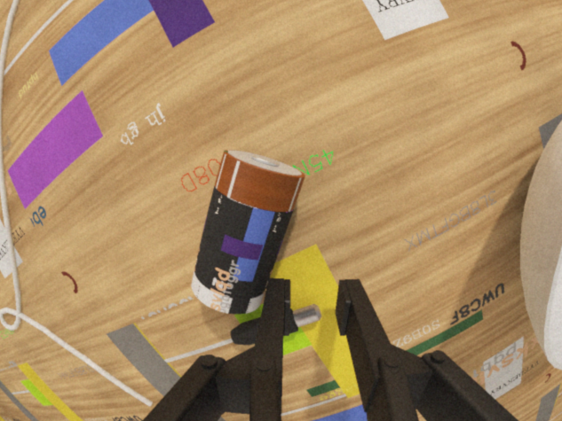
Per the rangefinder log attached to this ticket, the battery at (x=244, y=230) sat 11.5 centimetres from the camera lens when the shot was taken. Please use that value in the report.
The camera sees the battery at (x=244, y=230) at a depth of 11.5 centimetres.
